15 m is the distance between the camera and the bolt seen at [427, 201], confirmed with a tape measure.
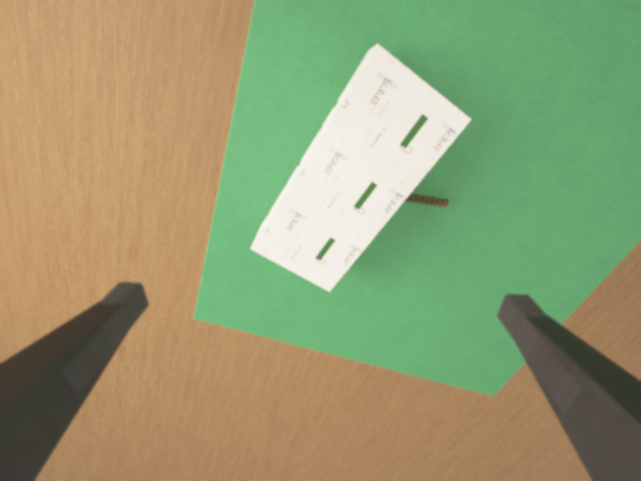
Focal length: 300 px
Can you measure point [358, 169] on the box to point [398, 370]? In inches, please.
15.9 inches.

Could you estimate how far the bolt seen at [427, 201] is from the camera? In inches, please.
Roughly 15.4 inches. The 15 m figure must have the wrong number or unit.

